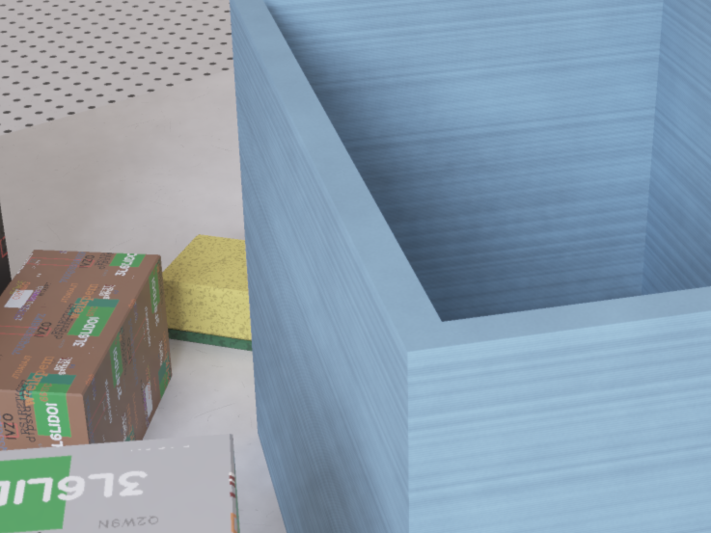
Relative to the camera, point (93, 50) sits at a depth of 151.4 in.
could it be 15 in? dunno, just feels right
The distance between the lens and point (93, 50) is 151.4 in.
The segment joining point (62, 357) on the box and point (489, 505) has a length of 12.2 in.
